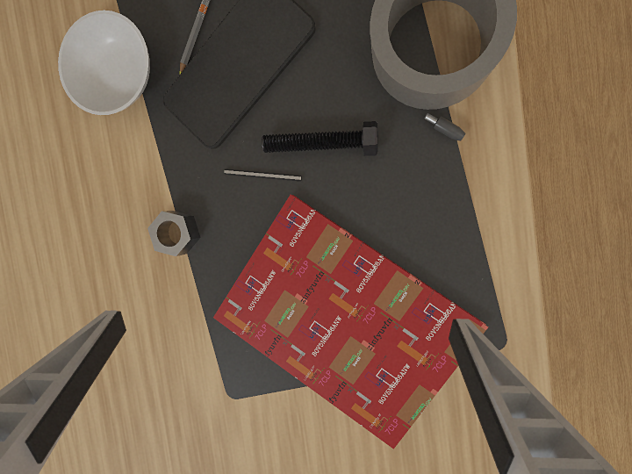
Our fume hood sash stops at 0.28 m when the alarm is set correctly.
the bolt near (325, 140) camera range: 0.334 m
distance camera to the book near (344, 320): 0.353 m
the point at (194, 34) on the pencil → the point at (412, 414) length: 0.398 m
